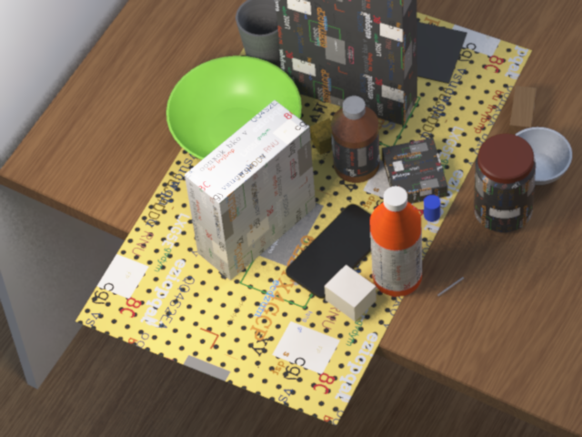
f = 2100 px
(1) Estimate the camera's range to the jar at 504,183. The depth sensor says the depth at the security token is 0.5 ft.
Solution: Approximately 9.1 ft.
